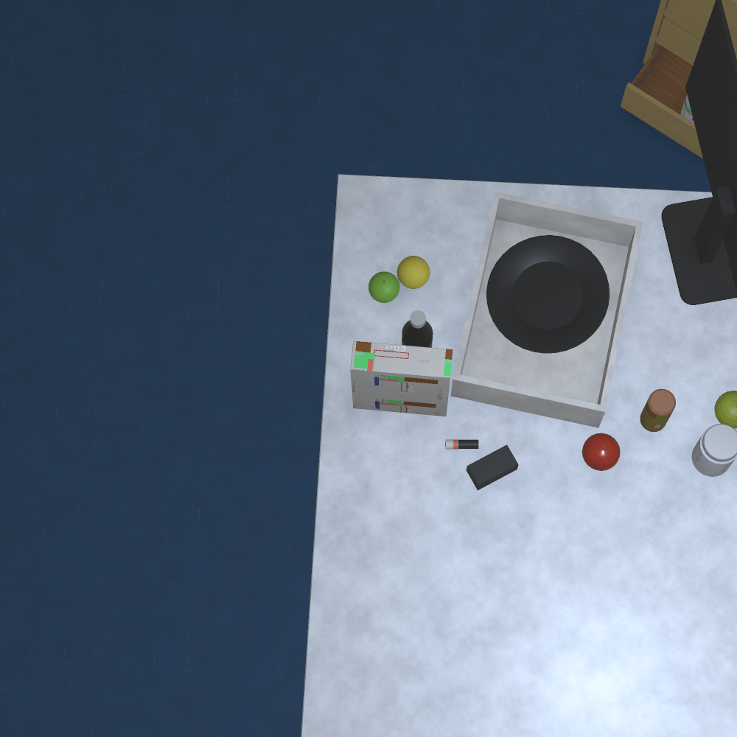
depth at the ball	12.3 ft
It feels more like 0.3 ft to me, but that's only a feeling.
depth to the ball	12.3 ft
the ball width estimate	0.2 ft
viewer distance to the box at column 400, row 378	11.5 ft
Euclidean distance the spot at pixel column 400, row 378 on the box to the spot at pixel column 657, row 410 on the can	1.7 ft
